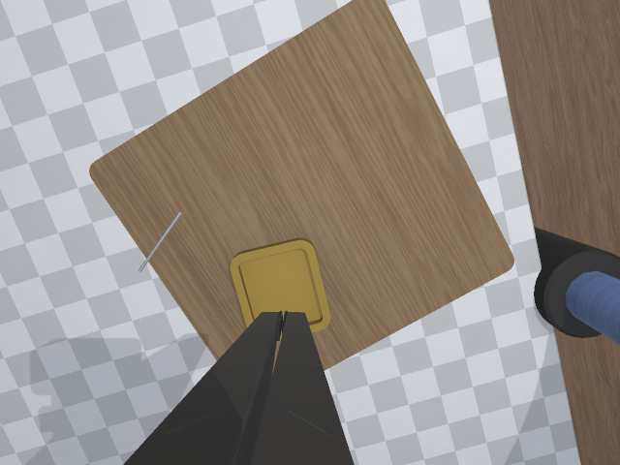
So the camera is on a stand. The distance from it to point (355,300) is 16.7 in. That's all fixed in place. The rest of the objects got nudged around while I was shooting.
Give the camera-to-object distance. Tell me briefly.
It's 16.7 in away.
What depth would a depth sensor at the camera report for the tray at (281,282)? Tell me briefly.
The camera is 16.4 in from the tray at (281,282).
